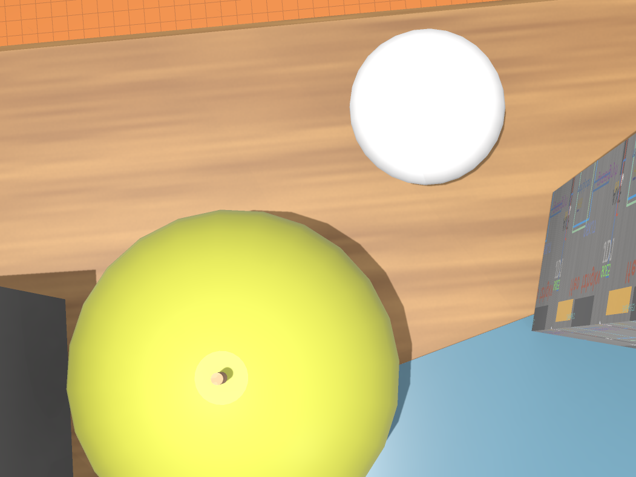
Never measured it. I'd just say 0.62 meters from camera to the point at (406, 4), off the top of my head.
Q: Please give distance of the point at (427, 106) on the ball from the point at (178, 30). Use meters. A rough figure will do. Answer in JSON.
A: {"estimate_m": 0.08}
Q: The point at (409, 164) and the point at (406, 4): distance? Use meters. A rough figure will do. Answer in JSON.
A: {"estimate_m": 1.03}
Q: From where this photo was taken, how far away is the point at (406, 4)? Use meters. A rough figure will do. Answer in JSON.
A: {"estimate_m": 1.3}
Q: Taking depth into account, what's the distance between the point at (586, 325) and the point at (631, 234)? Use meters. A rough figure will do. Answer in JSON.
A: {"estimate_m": 0.03}
